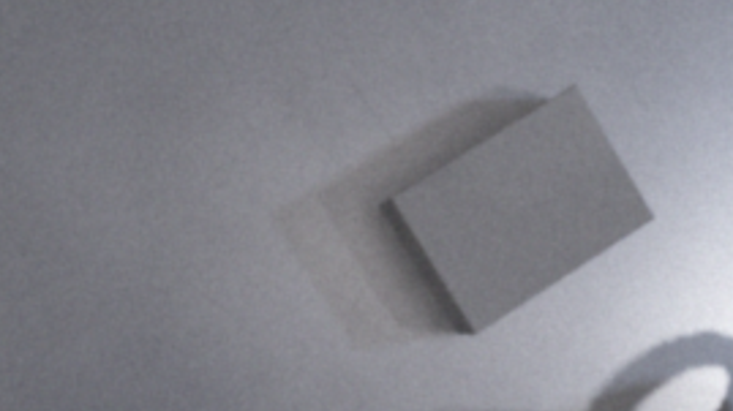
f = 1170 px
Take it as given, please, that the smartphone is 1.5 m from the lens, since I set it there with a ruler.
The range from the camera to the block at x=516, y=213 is 0.301 m.
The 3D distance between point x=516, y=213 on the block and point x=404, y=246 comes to 0.034 m.
